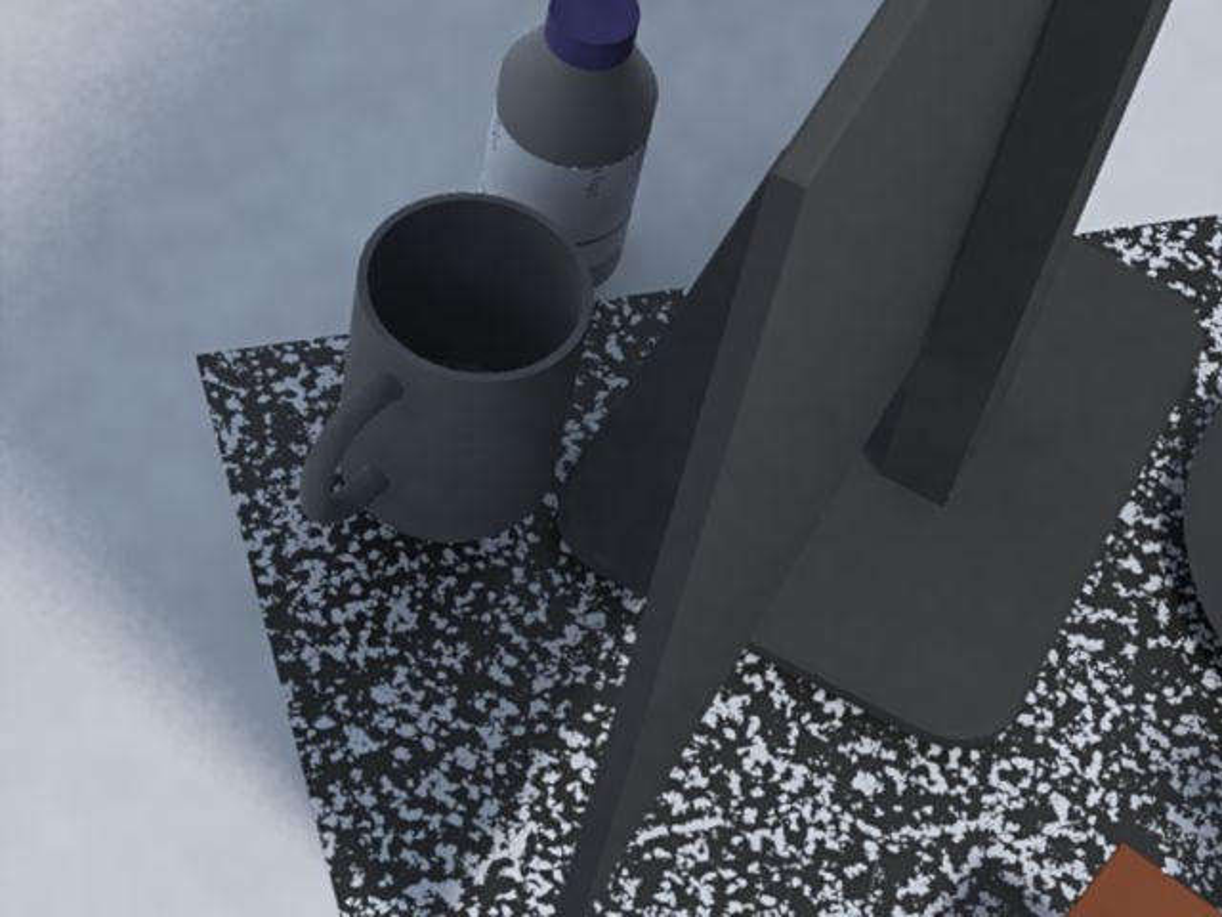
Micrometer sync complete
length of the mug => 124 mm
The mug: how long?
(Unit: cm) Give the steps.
True span ≈ 12.4 cm (as stated)
There's nothing to calculate: the length is 12.4 cm.
